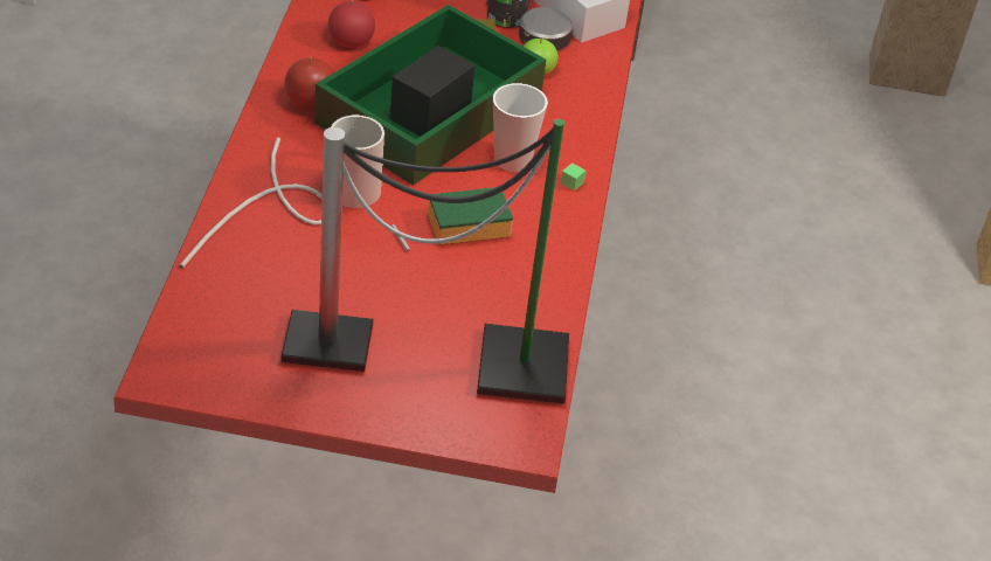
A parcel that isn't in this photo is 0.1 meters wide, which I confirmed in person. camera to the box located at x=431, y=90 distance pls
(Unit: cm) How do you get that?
Actual span: about 9.8 cm
Opposite edges: (412, 63), (449, 116)
Apparent span = sqrt((449 - 412)^2 + (116 - 63)^2) = 65 px
Focal length: about 1710 px
Distance from the camera = focal length * actual span / apparent span = 1710 * 9.8 / 65 = 257.8 cm
